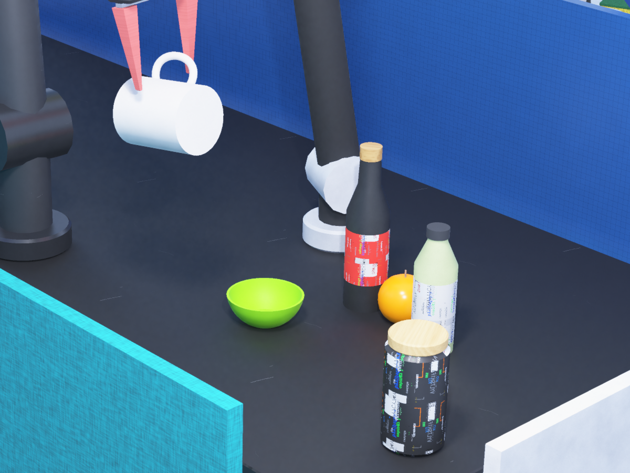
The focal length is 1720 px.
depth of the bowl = 234 centimetres
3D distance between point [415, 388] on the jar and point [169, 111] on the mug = 46 centimetres
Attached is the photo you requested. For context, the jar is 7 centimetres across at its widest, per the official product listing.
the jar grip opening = 7 centimetres
